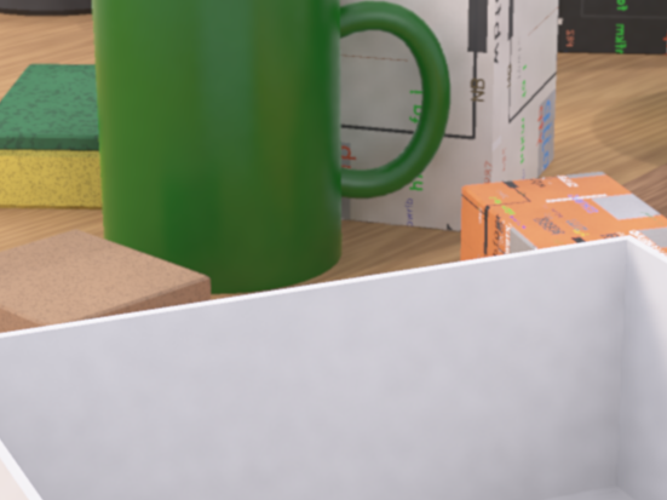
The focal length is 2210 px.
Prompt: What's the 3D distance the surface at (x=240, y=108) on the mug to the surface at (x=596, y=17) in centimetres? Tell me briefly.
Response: Around 33.5 cm.

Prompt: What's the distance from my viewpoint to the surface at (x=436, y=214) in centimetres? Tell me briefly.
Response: It's roughly 76.6 cm from the lens.

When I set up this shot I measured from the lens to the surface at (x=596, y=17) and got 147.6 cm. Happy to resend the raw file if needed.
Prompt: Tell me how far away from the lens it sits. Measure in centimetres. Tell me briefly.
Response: Depth: 147.6 cm.

